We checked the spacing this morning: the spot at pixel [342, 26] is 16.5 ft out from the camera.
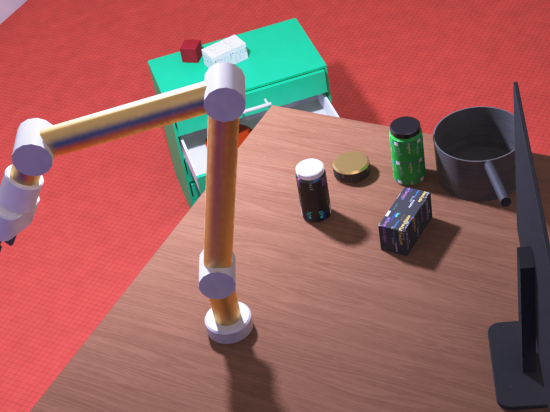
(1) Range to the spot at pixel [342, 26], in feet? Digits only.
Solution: 16.5
